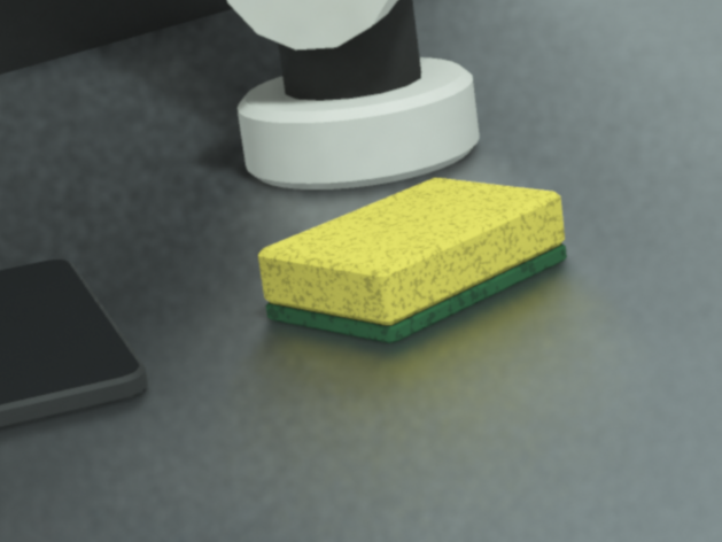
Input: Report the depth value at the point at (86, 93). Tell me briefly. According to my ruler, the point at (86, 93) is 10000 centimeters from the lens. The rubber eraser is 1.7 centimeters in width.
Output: About 113.3 centimeters, going by the photo. Is 10000 centimeters a typo?
